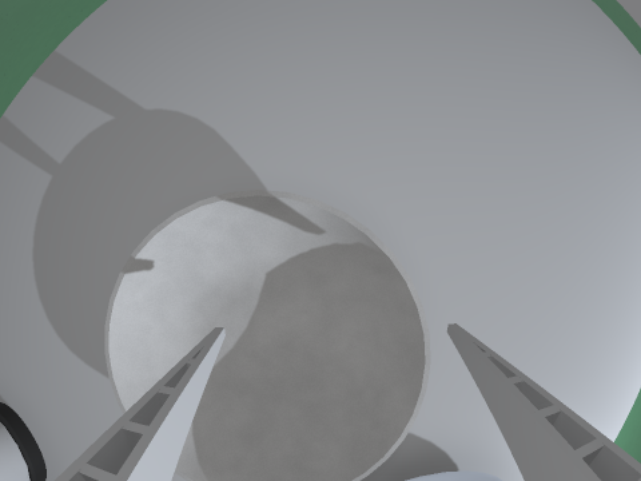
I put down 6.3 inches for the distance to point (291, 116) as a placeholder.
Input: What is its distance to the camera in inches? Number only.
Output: 7.4
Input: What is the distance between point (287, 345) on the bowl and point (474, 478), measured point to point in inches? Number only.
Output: 6.3
